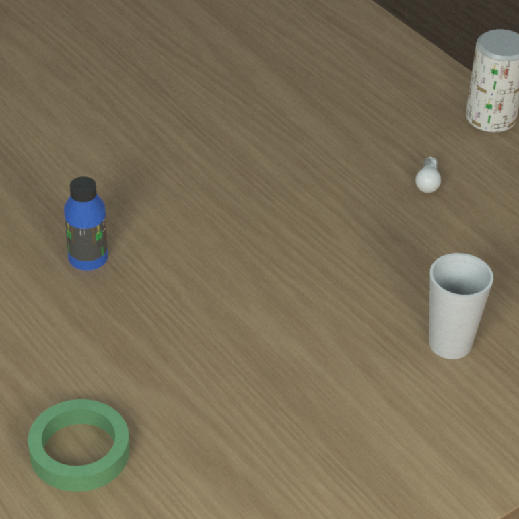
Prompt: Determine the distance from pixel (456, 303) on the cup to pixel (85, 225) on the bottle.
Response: Taking depth into account, pixel (456, 303) on the cup and pixel (85, 225) on the bottle are 0.43 m apart.

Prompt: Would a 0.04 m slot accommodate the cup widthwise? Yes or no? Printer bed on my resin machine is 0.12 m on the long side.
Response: No.

